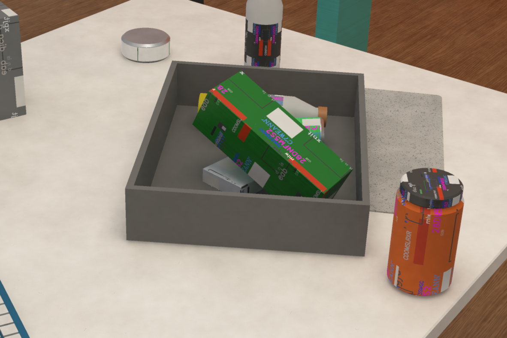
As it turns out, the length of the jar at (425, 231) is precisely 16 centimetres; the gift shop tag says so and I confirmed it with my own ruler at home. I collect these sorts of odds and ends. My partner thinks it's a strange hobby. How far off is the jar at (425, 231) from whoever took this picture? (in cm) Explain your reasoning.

Physical size = 16.0 cm, as given
Endpoints: (414, 294), (434, 168)
Size in pixels = √((434 - 414)² + (294 - 168)²) = 128 px
Focal length ≈ 1030 px
Distance = focal length · physical size / size in pixels = 1030 · 16.0 / 128 = 128.8 cm
